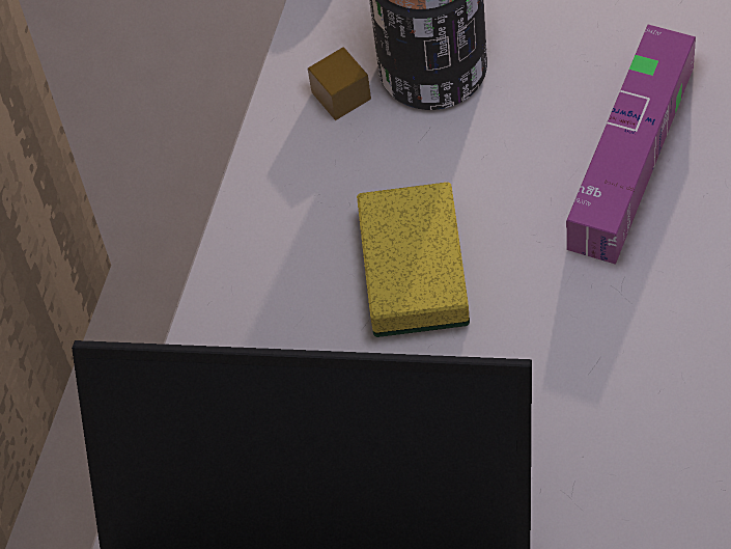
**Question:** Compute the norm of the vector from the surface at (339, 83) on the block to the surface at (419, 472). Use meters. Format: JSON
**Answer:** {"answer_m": 0.38}

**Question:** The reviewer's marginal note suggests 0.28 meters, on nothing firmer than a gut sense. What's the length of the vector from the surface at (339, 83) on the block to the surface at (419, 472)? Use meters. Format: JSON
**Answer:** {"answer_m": 0.38}

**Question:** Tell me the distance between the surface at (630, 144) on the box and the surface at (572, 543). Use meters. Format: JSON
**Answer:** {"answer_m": 0.32}

